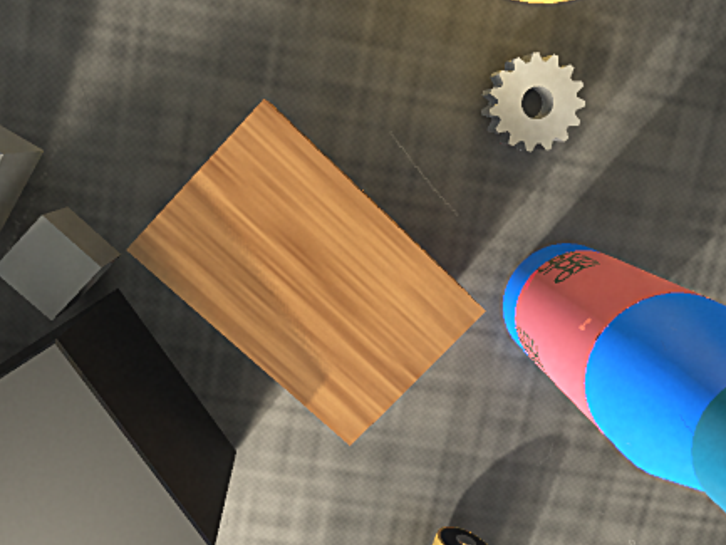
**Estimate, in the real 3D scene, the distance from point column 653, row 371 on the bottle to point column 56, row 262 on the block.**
16.6 cm

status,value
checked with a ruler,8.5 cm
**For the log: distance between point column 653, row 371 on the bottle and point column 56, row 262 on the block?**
8.5 cm

